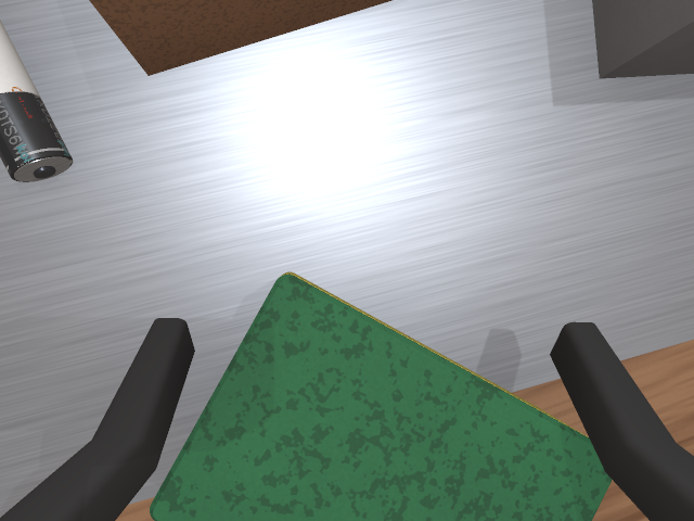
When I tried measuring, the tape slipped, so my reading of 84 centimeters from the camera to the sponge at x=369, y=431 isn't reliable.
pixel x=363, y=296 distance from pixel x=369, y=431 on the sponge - 4 centimeters
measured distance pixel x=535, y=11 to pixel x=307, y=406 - 13 centimeters
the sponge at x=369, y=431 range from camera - 9 centimeters
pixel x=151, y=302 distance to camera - 12 centimeters
